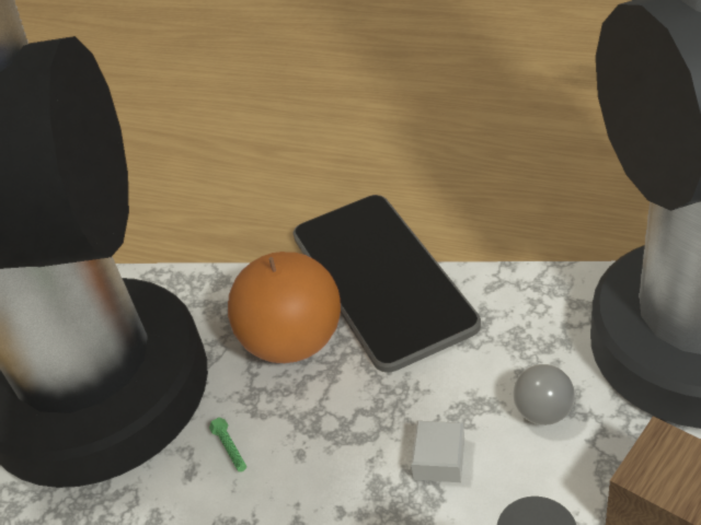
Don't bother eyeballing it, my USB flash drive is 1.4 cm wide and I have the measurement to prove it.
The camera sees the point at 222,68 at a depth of 85.5 cm.
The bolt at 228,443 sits 54.2 cm from the camera.
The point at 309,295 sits 55 cm from the camera.
